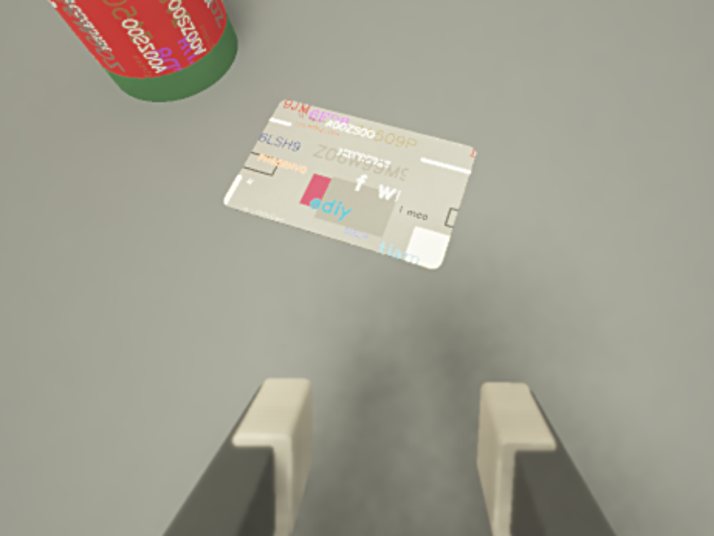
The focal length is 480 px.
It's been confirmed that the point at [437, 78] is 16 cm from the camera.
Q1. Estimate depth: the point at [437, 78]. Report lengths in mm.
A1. 160 millimetres

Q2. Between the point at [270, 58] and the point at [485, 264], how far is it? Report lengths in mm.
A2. 109 millimetres

